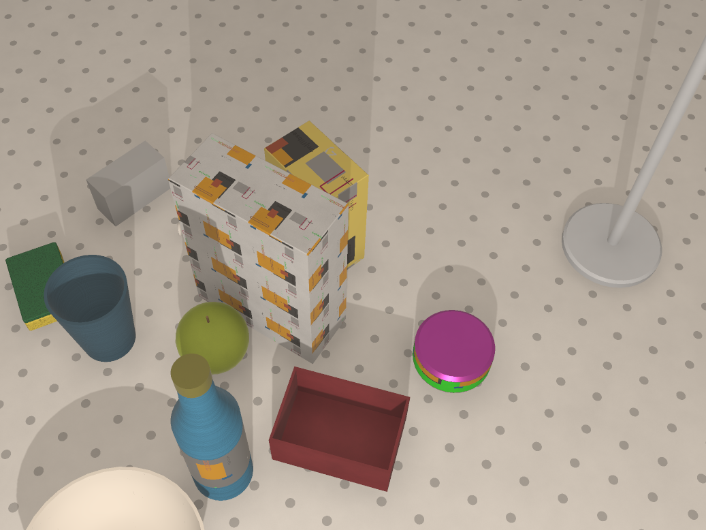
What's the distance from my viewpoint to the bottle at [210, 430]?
Maybe 69.9 cm.

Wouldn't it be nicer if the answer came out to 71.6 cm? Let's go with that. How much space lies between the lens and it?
It's roughly 69.9 cm from the lens.

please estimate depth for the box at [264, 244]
I'd say 76 cm.

